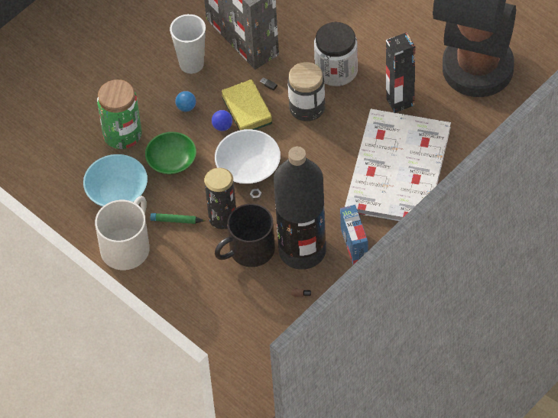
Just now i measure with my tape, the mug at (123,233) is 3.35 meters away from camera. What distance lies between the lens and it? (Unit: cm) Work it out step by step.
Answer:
Depth = 335.0 cm (given)
There's nothing to calculate: the depth is 335.0 cm.
